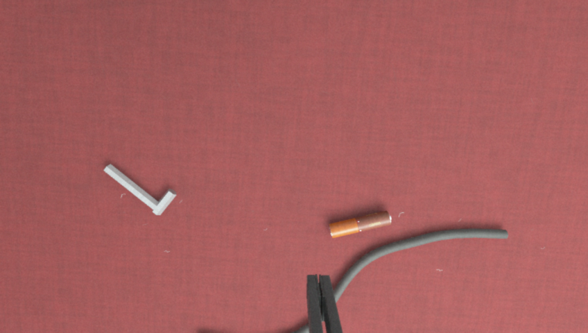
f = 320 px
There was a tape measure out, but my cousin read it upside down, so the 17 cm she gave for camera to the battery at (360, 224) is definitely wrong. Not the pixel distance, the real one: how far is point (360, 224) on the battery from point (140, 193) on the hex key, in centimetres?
16.2 cm

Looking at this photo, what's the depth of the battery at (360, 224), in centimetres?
23 cm

